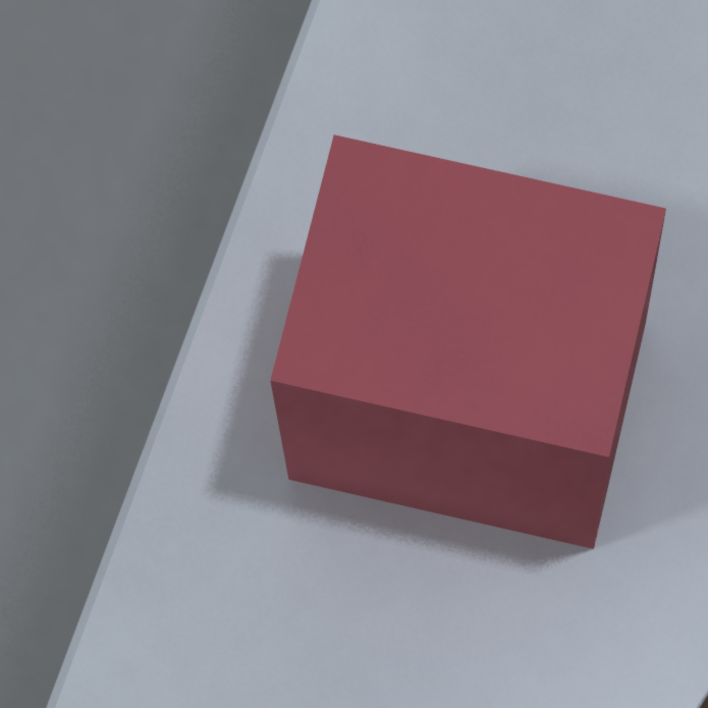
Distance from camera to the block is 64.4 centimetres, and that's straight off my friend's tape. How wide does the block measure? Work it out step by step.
Depth ≈ 64.4 cm (your figure)
Edge pixels: (290, 301), (632, 379)
Apparent size = sqrt((632 - 290)^2 + (379 - 301)^2) = 351 px
Focal length ≈ 3530 px
Physical size = depth * apparent size / focal length = 64.4 * 351 / 3530 = 6.4 cm
